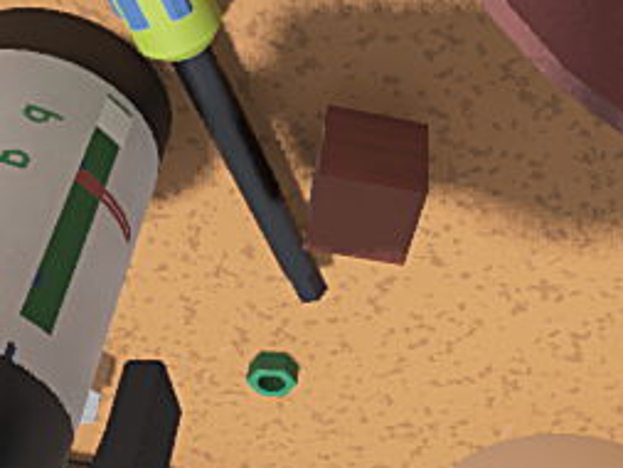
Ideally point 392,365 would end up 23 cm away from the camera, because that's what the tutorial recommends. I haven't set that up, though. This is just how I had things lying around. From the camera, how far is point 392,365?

27.7 cm.

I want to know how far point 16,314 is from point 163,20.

6 cm.

